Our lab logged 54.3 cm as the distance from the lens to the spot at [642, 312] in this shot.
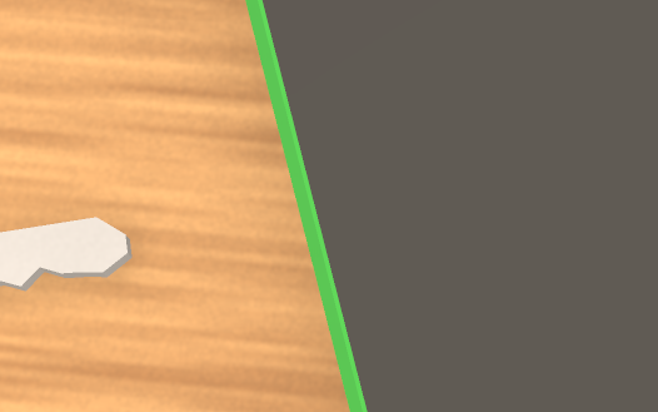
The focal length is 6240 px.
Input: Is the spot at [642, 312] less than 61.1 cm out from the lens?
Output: yes
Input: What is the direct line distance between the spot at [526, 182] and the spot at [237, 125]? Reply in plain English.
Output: It comes to 2.9 cm.
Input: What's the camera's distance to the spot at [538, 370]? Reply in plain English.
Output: 54.3 cm.
